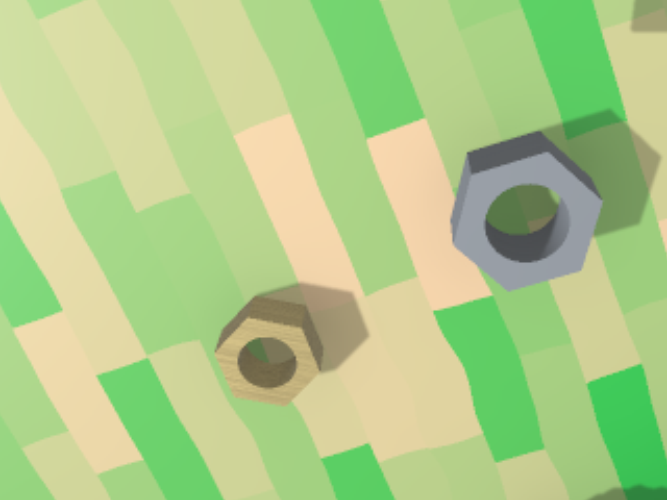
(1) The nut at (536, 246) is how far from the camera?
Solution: About 0.199 m
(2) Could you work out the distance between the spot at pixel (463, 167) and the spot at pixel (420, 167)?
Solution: About 0.009 m
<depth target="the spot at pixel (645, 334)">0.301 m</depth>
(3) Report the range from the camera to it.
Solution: 0.301 m
